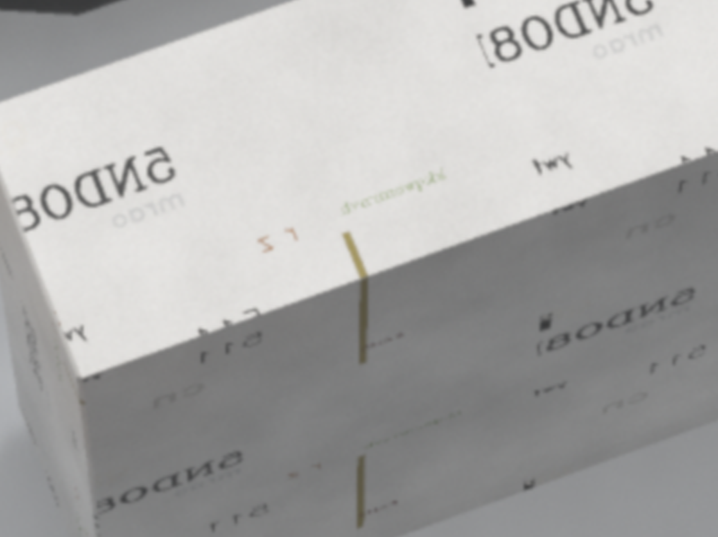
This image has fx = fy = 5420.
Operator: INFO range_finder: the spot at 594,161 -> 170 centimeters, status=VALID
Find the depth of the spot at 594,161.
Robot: 170 centimeters.
